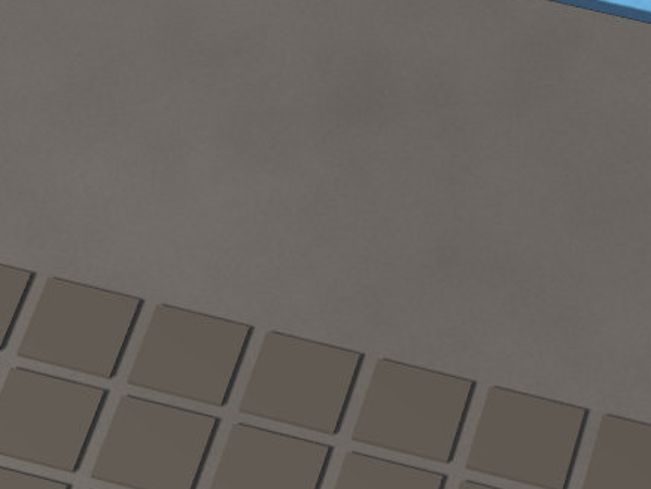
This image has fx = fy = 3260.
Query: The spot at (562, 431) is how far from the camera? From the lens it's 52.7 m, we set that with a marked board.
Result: About 52.7 cm, going by the photo. Is 52.7 m a typo?
